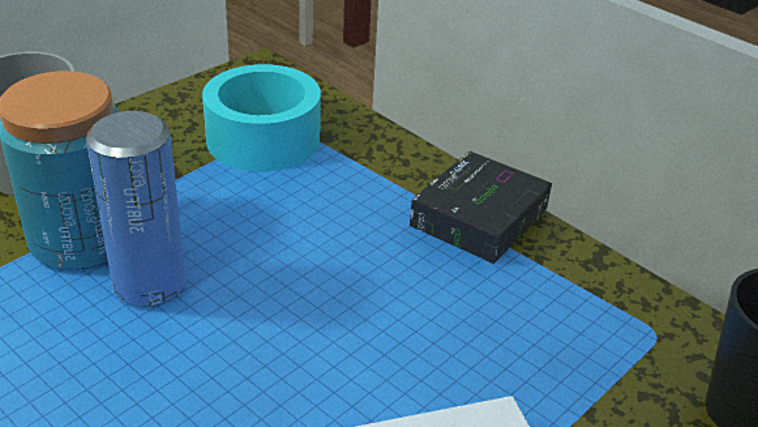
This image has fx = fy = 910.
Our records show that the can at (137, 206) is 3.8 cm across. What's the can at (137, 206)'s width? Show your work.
Real size ≈ 3.8 cm (your figure)
Answer: 3.8 cm
